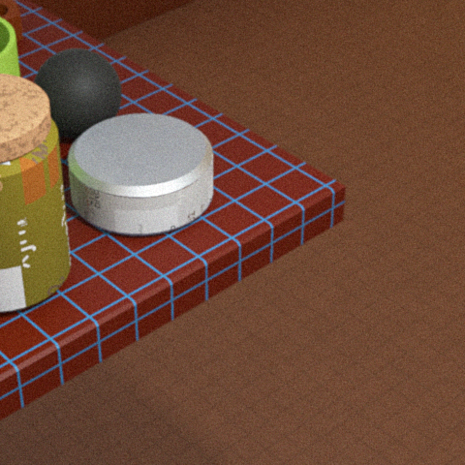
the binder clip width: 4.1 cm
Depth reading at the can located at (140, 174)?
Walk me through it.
Real size: about 8.2 cm
Edges: (70, 174), (212, 174)
Apparent size = 212 - 70 = 142 px
Focal length: about 1240 px
Depth = focal length * real size / apparent size = 1240 * 8.2 / 142 = 71.6 cm
